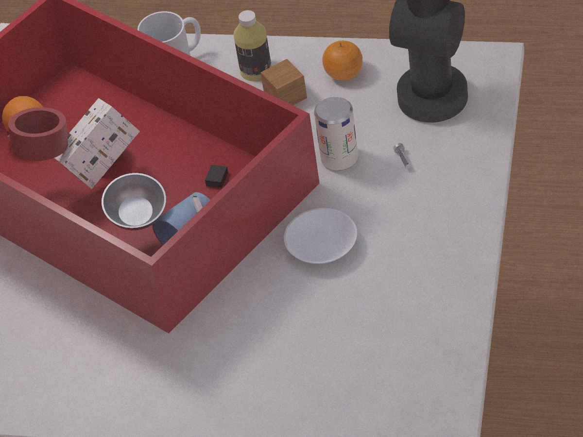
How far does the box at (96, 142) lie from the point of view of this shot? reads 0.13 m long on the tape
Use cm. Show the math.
Actual size = 13.0 cm, as given
Opposite edges: (71, 172), (120, 113)
Size in pixels = sqrt((120 - 71)^2 + (172 - 113)^2) = 77 px
Focal length: about 1920 px
Distance from the camera = focal length * actual size / size in pixels = 1920 * 13.0 / 77 = 324.2 cm
